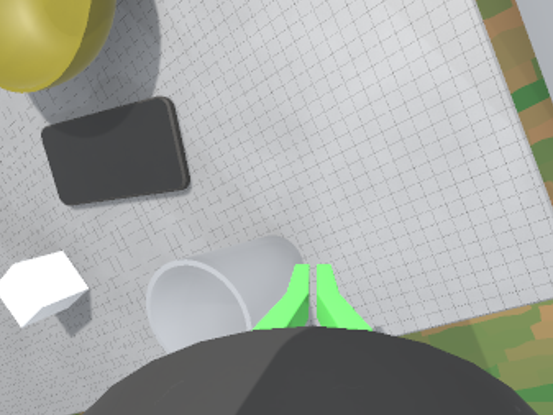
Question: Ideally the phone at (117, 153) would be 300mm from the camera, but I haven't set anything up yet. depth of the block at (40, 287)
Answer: 337mm

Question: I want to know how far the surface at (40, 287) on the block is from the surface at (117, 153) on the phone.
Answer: 146mm

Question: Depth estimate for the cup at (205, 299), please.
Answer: 233mm

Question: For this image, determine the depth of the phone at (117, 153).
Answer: 308mm

